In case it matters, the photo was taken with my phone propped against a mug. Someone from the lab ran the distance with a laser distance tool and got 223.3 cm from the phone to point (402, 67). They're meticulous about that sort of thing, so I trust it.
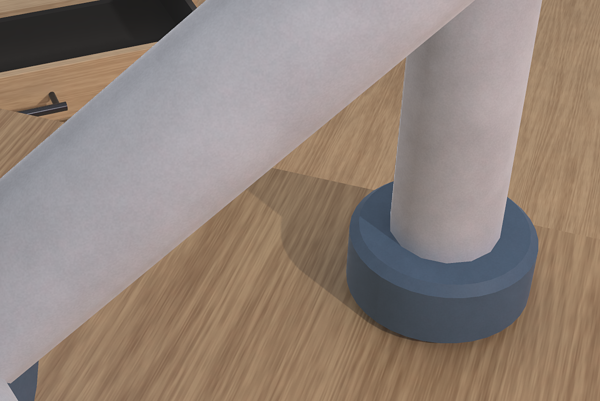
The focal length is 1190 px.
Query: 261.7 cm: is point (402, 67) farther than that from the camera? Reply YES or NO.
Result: NO
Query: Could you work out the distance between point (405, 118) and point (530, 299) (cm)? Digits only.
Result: 11.8
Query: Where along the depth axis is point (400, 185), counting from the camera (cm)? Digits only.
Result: 51
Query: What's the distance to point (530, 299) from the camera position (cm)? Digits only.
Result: 55
